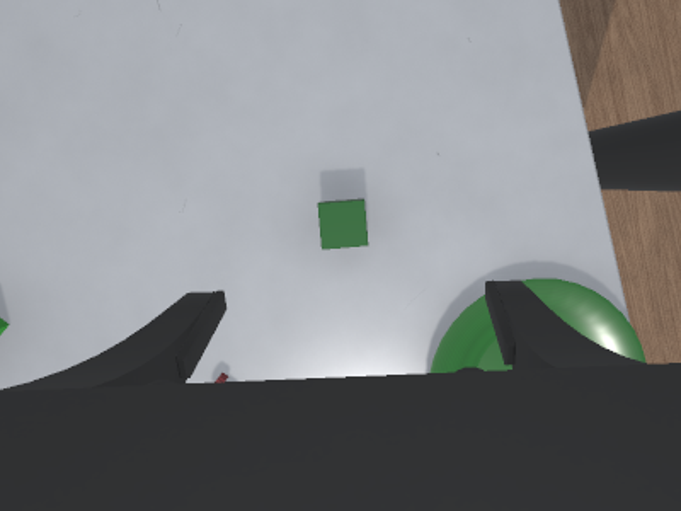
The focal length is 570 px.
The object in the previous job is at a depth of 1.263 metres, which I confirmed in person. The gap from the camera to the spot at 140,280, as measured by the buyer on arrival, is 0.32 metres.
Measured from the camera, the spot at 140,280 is 0.32 metres away.
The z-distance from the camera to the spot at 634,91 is 0.766 metres.
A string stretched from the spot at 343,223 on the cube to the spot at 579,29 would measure 0.654 metres.
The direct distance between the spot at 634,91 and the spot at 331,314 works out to 0.675 metres.
